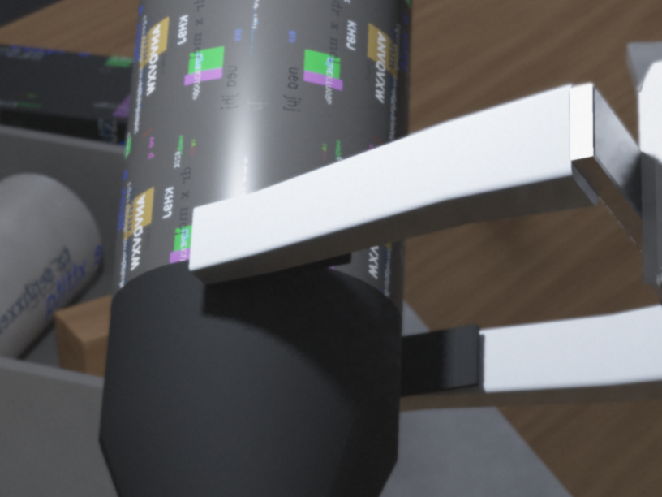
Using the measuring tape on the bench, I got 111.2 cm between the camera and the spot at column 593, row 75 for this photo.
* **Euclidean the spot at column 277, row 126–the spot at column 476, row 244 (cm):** 50.6
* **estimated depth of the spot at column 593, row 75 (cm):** 111.2
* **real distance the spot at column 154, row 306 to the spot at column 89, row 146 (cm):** 46.9
